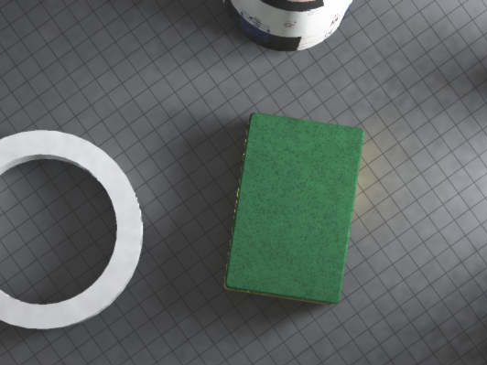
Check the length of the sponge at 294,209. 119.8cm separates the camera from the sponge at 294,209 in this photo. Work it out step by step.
Distance ≈ 119.8 cm, as given
Edges: (281, 296), (307, 120)
Apparent size = sqrt((307 - 281)^2 + (296 - 120)^2) = 178 px
Focal length ≈ 1820 px
True size = distance * apparent size / focal length = 119.8 * 178 / 1820 = 11.7 cm
